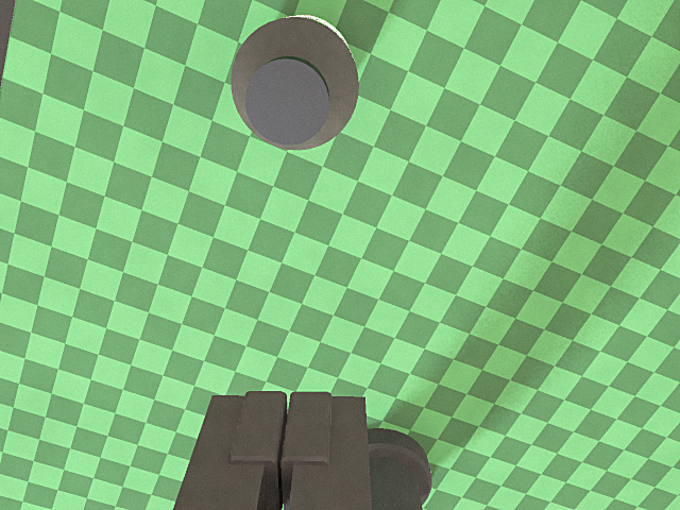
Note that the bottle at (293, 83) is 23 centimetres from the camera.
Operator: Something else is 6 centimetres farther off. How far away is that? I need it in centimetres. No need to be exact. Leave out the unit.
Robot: 29
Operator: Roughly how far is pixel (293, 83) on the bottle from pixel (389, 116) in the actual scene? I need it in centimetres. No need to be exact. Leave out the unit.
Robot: 19
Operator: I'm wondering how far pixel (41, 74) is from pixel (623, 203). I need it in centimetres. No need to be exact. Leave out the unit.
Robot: 46
